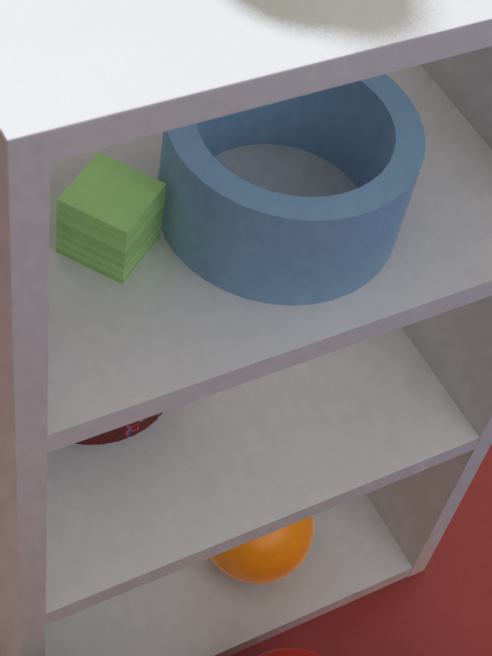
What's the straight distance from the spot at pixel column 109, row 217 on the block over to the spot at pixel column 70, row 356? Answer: About 0.052 m.
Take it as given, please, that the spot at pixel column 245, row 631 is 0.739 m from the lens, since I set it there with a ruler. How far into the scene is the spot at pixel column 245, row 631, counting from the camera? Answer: 0.739 m.
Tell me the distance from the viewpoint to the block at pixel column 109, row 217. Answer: About 0.477 m.
